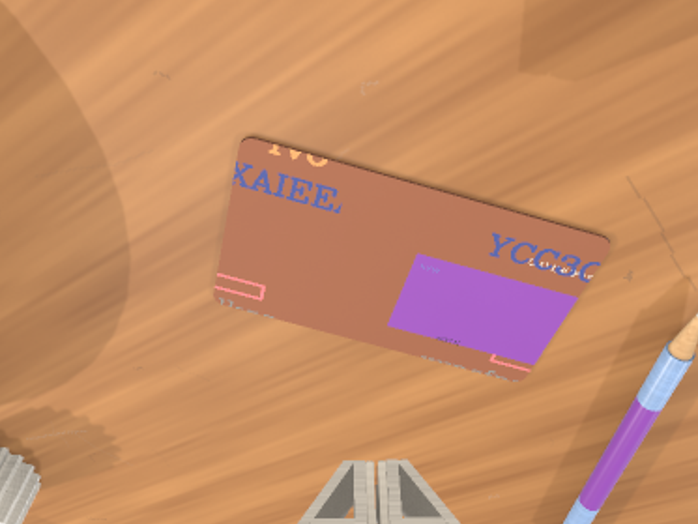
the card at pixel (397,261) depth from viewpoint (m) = 0.179
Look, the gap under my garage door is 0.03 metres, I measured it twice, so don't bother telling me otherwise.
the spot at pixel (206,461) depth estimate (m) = 0.251
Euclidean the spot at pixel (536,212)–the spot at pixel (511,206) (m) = 0.006
